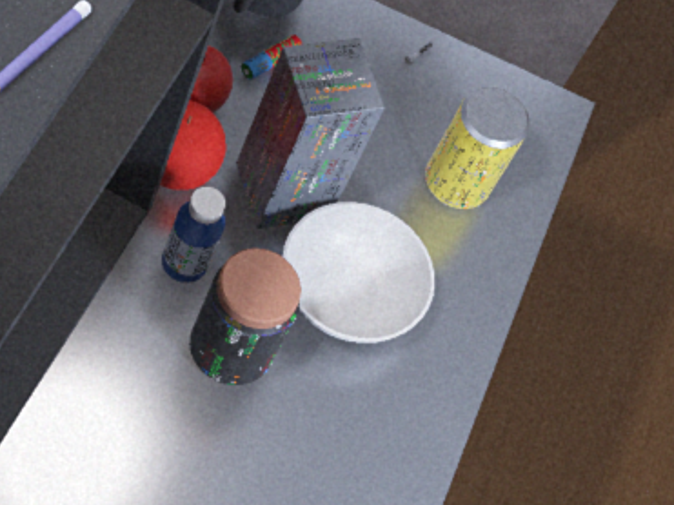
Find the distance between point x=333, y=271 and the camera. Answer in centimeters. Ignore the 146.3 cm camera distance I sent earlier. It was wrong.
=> 189cm
